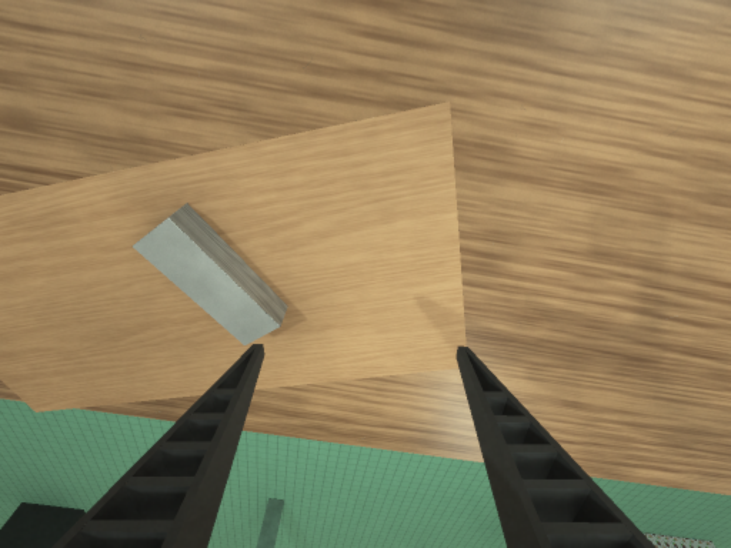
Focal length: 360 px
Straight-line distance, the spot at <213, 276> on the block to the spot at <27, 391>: 0.268 m.
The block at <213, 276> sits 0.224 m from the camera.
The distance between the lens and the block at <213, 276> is 0.224 m.
